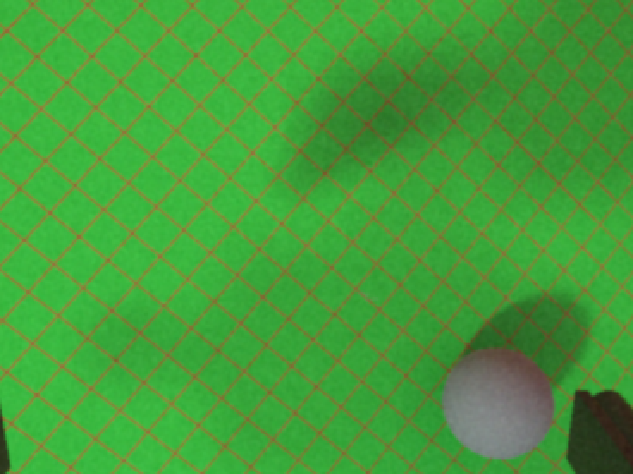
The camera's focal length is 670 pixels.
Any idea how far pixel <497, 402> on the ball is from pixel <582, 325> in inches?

Just about 2 inches.

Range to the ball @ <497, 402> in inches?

Roughly 6.3 inches.

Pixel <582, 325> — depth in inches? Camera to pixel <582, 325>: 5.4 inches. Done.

The depth is 5.4 inches.

